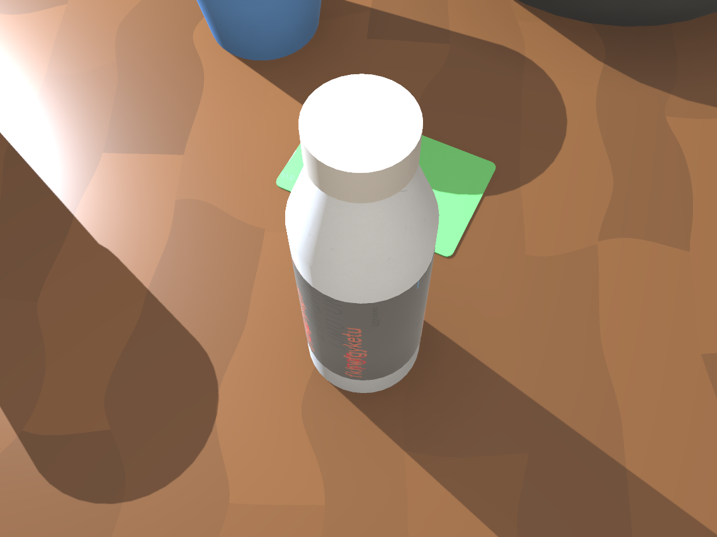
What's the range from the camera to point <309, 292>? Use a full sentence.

Seen from the camera, point <309, 292> lies at a depth of 23 cm.

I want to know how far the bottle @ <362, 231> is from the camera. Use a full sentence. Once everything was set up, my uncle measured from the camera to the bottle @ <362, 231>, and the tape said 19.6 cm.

The range from the camera to the bottle @ <362, 231> is 19.6 cm.

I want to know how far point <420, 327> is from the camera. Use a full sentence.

The distance between the lens and point <420, 327> is 27.1 cm.

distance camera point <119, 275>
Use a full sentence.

The z-distance from the camera to point <119, 275> is 31.9 cm.

